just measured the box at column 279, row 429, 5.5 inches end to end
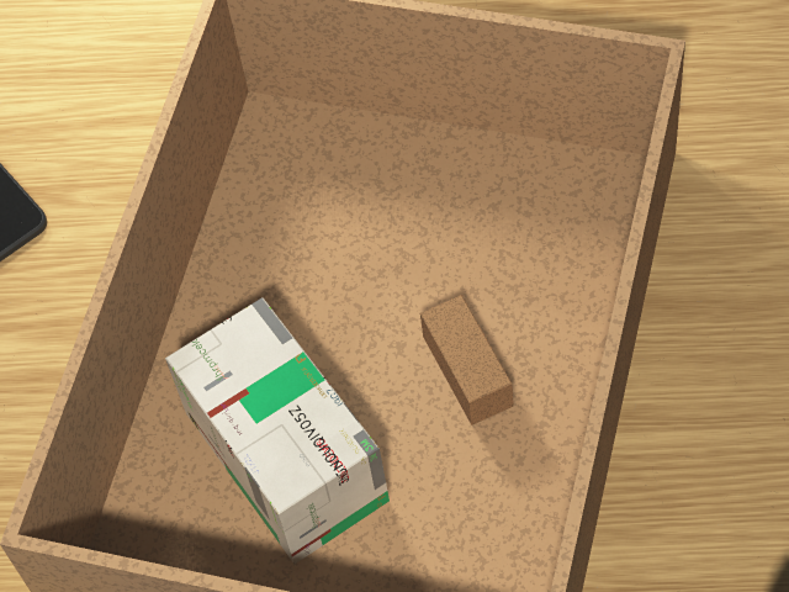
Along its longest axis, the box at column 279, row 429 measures 5.5 inches.
